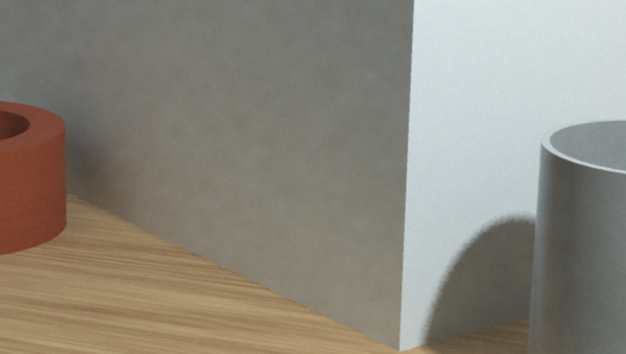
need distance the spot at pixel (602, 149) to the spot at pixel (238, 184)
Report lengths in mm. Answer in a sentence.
The segment joining the spot at pixel (602, 149) and the spot at pixel (238, 184) has a length of 170 mm.

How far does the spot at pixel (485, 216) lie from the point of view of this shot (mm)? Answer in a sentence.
The camera sees the spot at pixel (485, 216) at a depth of 682 mm.

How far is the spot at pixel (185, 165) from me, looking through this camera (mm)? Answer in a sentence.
Seen from the camera, the spot at pixel (185, 165) lies at a depth of 777 mm.

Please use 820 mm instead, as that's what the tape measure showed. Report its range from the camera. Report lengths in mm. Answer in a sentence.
The spot at pixel (185, 165) has a depth from the camera of 820 mm.

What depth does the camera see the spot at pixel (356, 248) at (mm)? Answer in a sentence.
Relative to the camera, the spot at pixel (356, 248) sits at a depth of 722 mm.

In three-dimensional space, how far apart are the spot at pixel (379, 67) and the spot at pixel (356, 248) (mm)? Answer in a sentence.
The straight-line distance between the spot at pixel (379, 67) and the spot at pixel (356, 248) is 80 mm.

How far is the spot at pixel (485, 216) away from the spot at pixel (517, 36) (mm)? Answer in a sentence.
As the crow flies, the spot at pixel (485, 216) to the spot at pixel (517, 36) is 76 mm.

